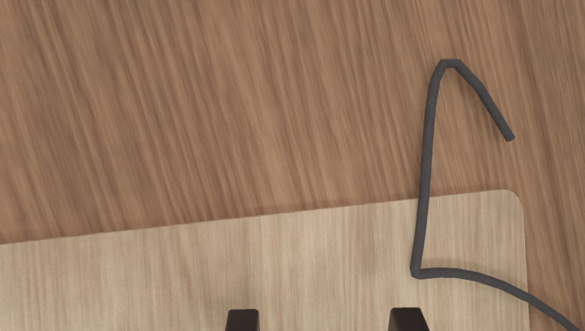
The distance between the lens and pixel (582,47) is 20.3 centimeters.
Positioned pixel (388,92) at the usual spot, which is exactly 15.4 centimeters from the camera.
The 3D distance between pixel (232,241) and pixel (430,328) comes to 9.2 centimeters.
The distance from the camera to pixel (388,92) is 15.4 centimeters.
